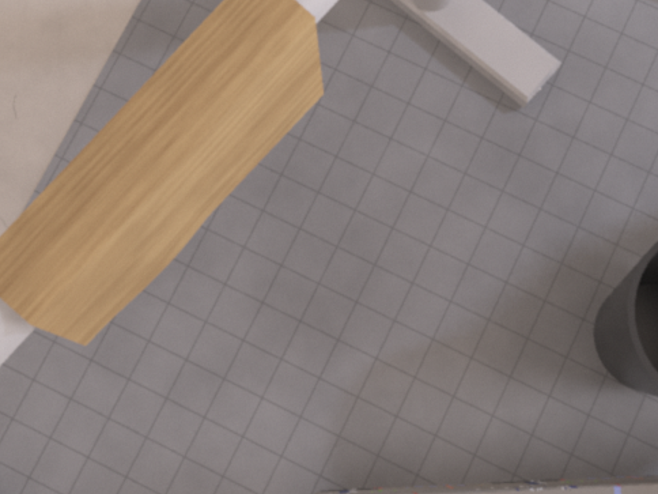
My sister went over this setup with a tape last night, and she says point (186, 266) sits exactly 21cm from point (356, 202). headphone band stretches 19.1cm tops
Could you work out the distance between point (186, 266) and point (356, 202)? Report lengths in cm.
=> 21
